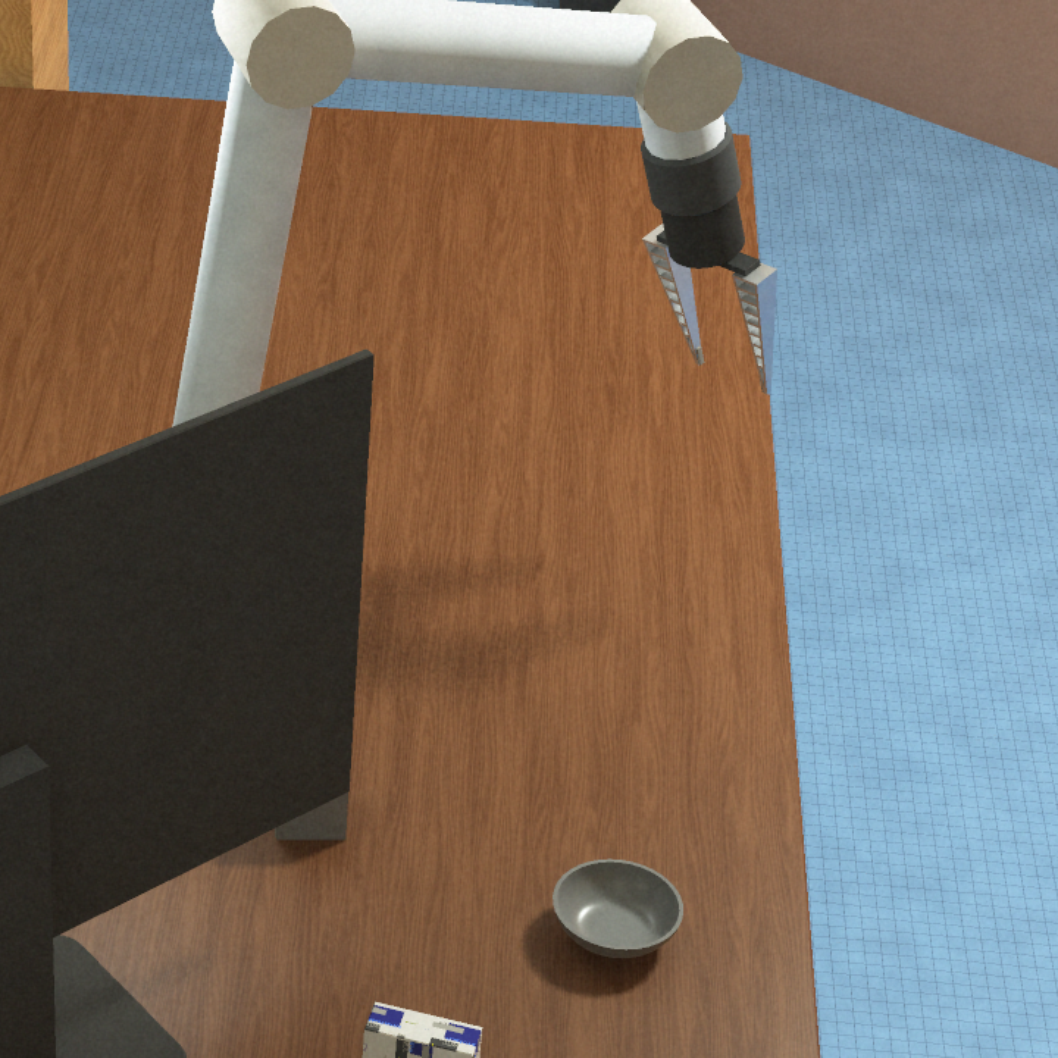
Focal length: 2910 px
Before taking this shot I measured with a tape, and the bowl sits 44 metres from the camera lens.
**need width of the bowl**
Around 0.09 metres across.

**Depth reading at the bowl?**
Roughly 2.1 metres. The 44 metres figure must have the wrong number or unit.

